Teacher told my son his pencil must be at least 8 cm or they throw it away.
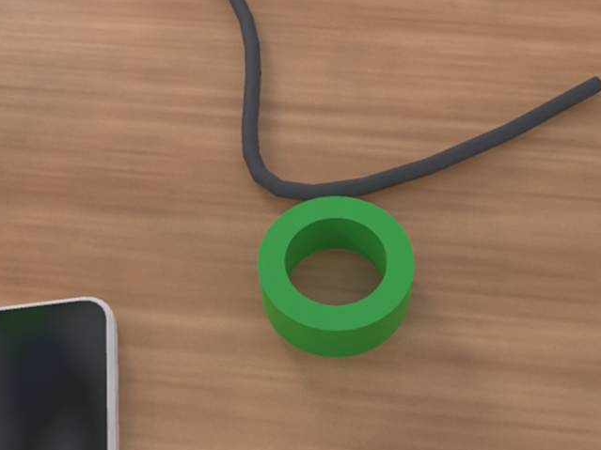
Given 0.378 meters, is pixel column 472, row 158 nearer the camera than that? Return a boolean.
True
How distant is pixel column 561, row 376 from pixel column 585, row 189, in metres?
0.073
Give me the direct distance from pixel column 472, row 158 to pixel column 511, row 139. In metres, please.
0.016
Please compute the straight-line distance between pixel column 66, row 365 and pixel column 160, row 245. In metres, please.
0.054
